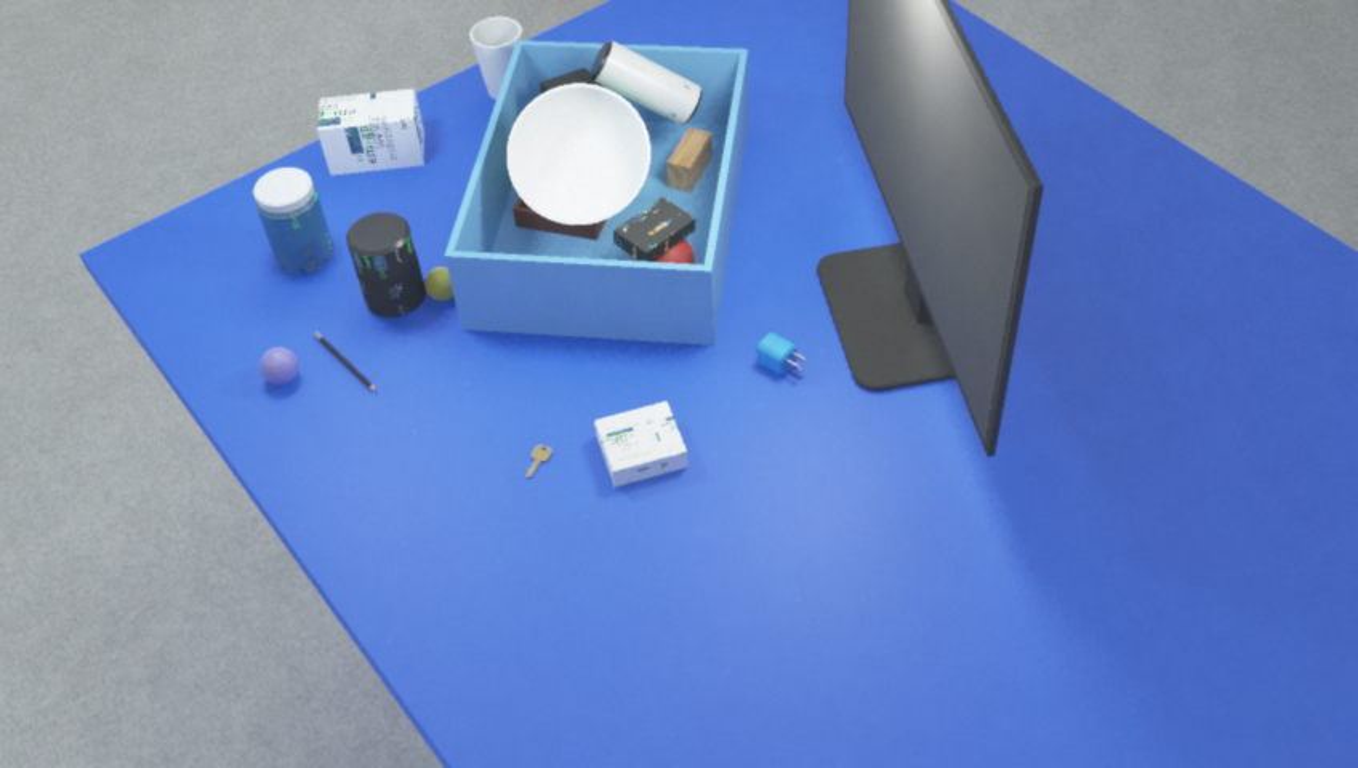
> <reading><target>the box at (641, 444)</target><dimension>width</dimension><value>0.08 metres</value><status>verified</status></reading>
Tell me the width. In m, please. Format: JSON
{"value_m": 0.08}
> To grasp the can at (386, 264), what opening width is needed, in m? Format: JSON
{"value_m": 0.07}
